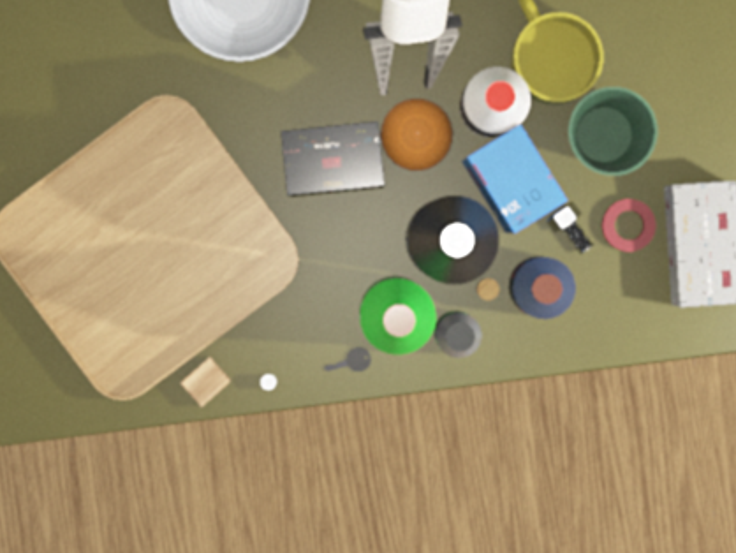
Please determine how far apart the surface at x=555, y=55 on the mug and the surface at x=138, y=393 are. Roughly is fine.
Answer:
0.6 metres.
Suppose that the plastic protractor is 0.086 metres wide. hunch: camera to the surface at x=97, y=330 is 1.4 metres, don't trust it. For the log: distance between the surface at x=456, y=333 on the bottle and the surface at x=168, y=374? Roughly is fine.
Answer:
0.3 metres.
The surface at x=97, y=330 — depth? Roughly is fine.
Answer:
2.9 metres.
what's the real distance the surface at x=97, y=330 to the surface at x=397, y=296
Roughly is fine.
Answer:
0.4 metres.
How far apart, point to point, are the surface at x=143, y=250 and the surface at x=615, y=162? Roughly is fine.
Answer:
0.5 metres.
